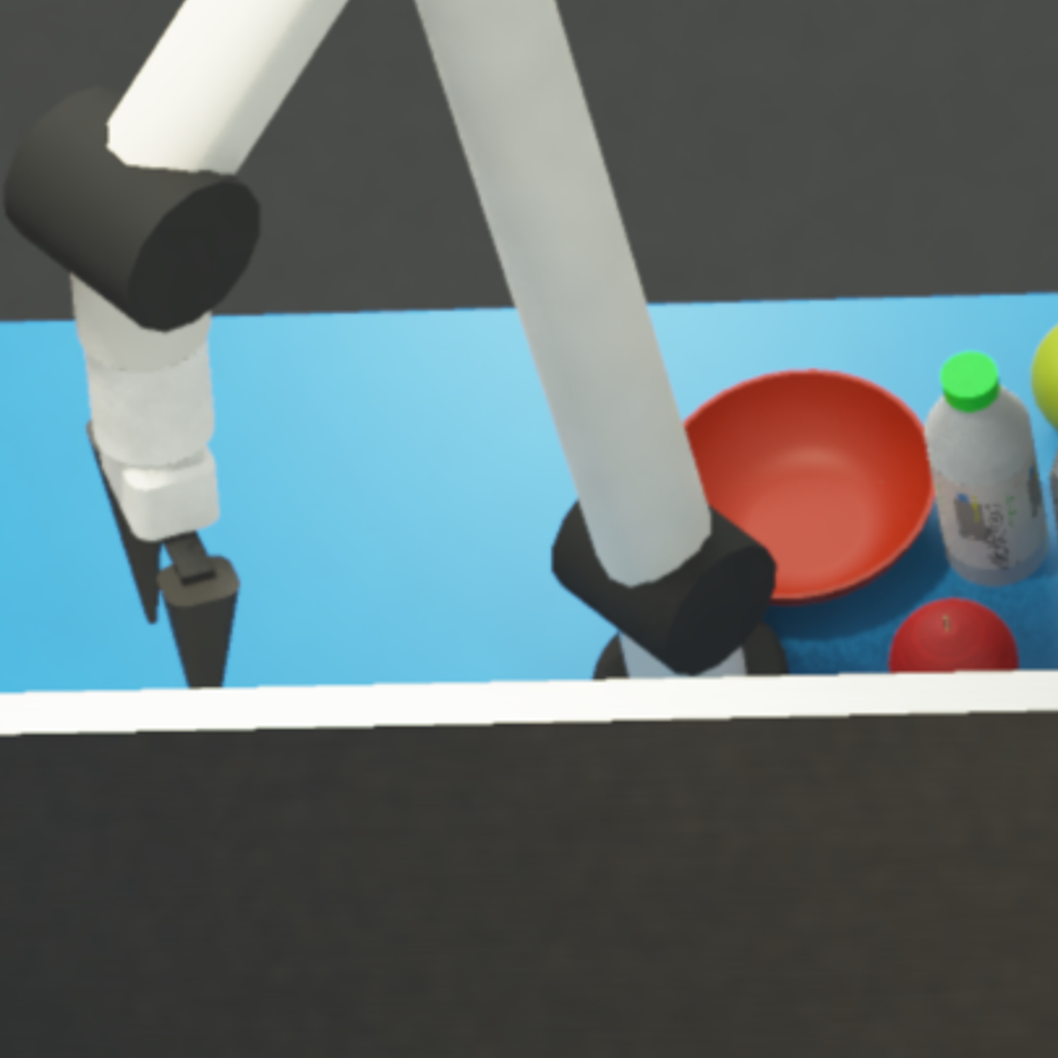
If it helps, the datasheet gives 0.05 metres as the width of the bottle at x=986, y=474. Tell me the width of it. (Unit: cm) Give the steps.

True span = 5.0 cm (as stated)
No estimate is needed, so the answer is 5.0 cm.
